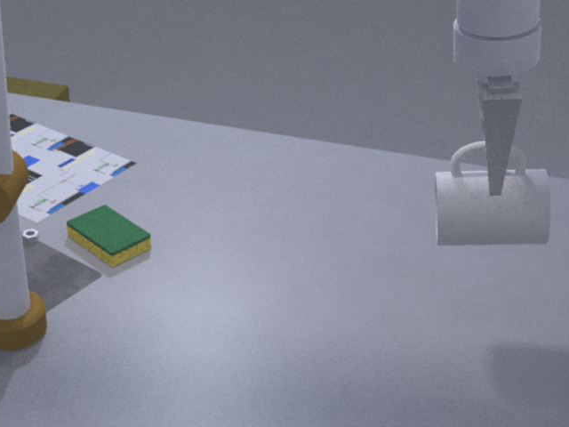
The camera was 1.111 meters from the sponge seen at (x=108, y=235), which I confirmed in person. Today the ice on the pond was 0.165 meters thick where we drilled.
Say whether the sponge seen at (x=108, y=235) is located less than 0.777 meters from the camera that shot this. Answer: No
